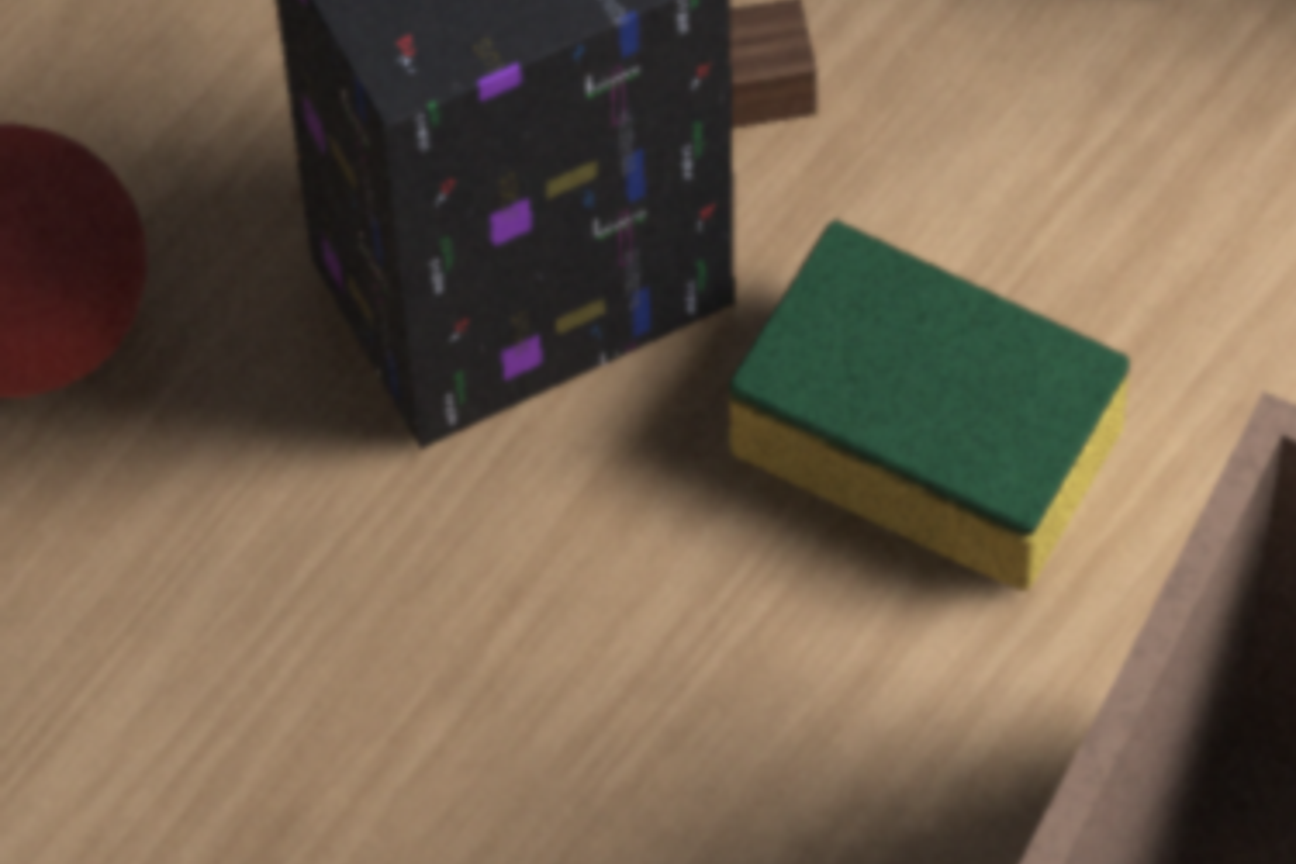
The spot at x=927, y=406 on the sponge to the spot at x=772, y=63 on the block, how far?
As the crow flies, the spot at x=927, y=406 on the sponge to the spot at x=772, y=63 on the block is 0.12 meters.

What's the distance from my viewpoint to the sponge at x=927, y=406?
The camera is separated from the sponge at x=927, y=406 by 1.56 meters.

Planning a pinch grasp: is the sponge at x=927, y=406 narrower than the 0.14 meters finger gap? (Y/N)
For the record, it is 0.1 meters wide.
Y

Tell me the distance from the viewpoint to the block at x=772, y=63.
The z-distance from the camera to the block at x=772, y=63 is 1.78 meters.

